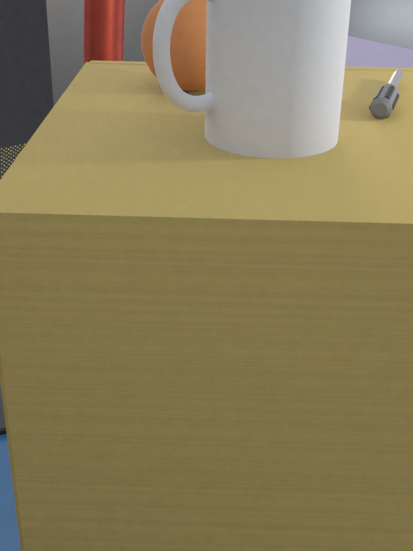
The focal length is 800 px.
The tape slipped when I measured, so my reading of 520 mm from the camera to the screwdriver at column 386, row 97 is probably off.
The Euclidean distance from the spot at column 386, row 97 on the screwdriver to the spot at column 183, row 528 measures 315 mm.
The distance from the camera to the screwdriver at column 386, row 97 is 549 mm.
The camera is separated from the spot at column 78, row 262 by 410 mm.
